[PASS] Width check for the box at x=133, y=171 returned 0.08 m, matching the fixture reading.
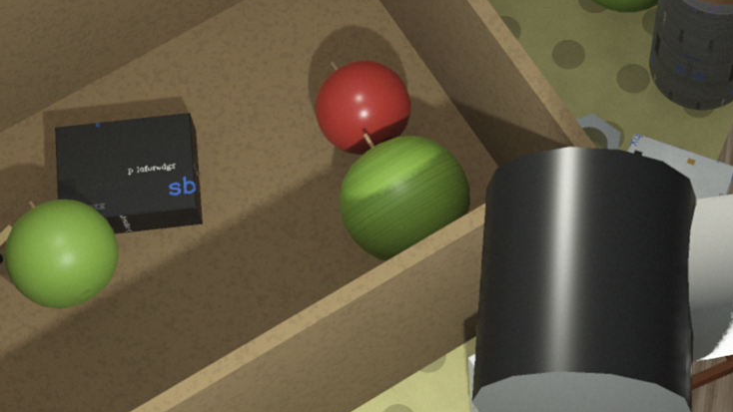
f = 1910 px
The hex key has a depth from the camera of 1.07 m.
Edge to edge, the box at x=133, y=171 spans 0.08 m.
